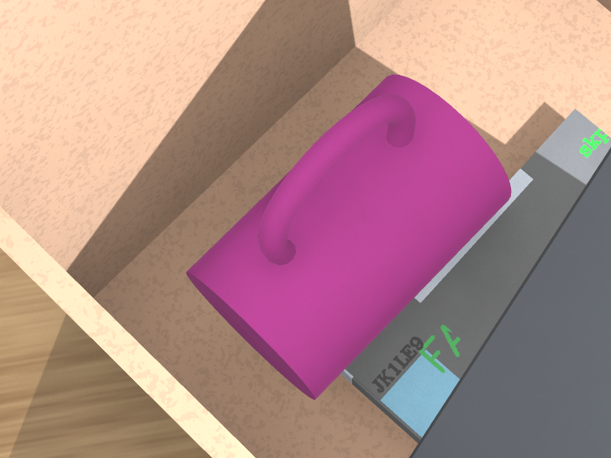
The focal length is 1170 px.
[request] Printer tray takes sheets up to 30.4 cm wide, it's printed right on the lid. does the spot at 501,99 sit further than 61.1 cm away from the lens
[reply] No
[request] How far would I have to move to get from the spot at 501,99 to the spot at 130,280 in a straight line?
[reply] 17.6 cm
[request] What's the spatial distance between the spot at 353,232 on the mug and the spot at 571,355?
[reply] 14.5 cm
